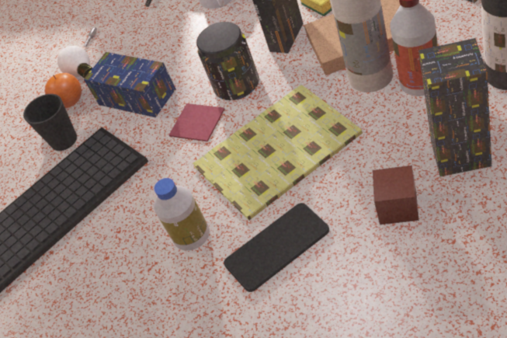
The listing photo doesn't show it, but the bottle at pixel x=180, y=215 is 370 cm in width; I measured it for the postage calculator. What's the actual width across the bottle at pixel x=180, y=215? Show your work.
370 cm can't be right, so I'll go by the picture.
Distance ≈ 113.5 cm
Opposite edges: (161, 223), (196, 204)
Size in the image = sqrt((196 - 161)^2 + (223 - 204)^2) = 40 px
Focal length ≈ 790 px
True size = distance * size in the image / focal length = 113.5 * 40 / 790 = 5.7 cm
